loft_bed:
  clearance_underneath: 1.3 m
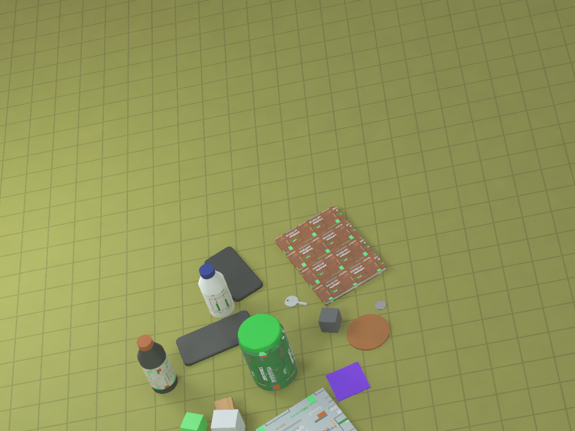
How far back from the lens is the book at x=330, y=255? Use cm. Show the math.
Physical size ≈ 14.9 cm
Edge pixels: (302, 276), (358, 233)
Size in the image = √((358 - 302)² + (276 - 233)²) = 71 px
Focal length ≈ 1490 px
Distance = focal length × physical size / size in the image = 1490 × 14.9 / 71 = 312.7 cm
